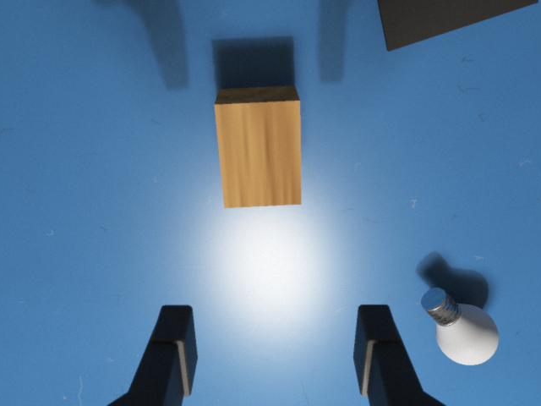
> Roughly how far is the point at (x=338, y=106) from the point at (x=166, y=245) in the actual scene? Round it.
10 cm
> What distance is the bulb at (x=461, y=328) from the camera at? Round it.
23 cm
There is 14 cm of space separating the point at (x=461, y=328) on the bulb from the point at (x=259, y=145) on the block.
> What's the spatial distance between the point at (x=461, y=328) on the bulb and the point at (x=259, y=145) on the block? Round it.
14 cm
